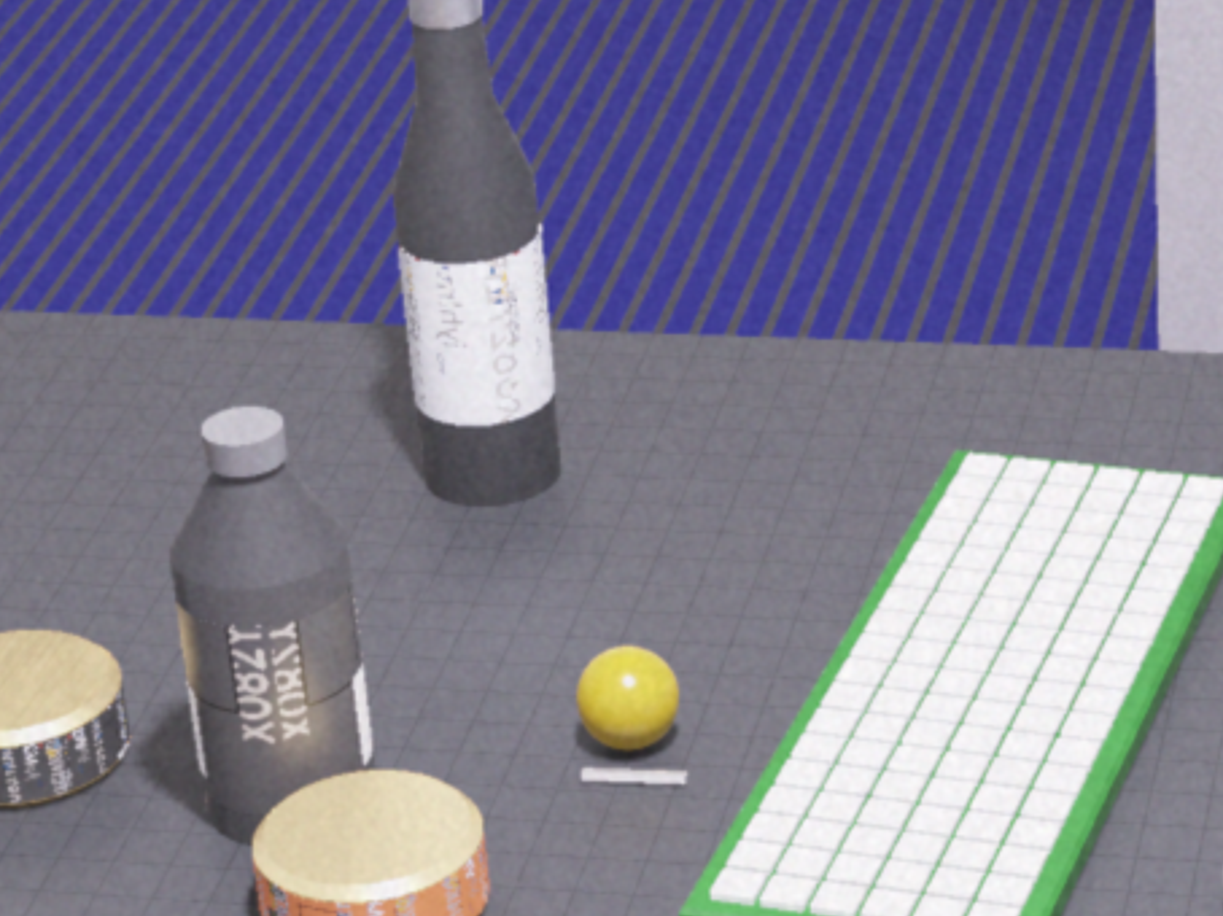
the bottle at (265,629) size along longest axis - 0.15 m
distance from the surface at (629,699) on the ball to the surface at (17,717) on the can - 0.24 m
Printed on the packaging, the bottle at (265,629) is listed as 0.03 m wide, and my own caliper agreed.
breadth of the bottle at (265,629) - 0.03 m
